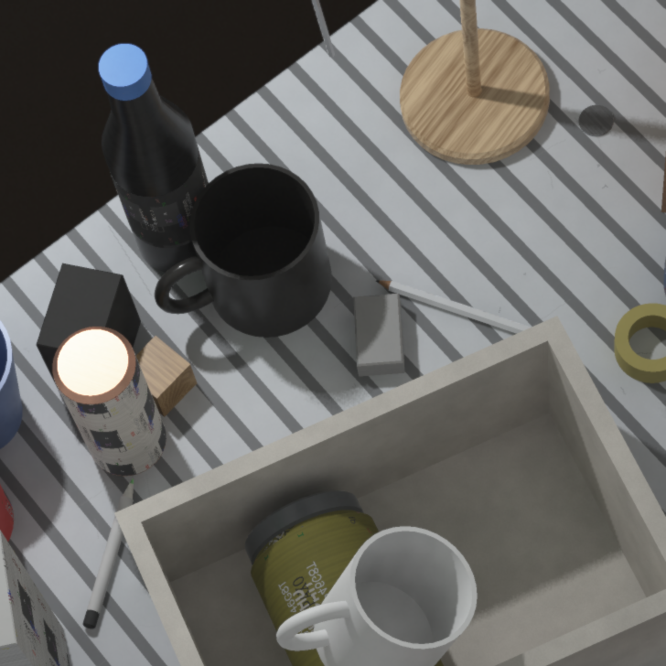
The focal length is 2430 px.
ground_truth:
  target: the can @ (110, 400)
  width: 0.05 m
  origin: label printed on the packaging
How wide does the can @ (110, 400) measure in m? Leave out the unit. 0.05
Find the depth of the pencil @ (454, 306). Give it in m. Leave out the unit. 1.58
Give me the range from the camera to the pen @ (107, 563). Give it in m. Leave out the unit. 1.55
